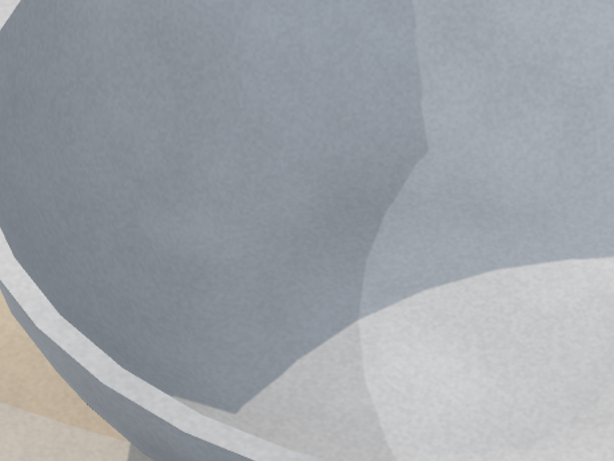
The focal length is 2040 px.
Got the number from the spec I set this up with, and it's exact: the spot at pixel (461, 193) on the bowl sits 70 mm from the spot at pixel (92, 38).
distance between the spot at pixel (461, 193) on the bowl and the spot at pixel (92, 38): 70 mm.
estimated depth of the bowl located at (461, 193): 358 mm.
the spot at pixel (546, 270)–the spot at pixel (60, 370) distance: 102 mm.
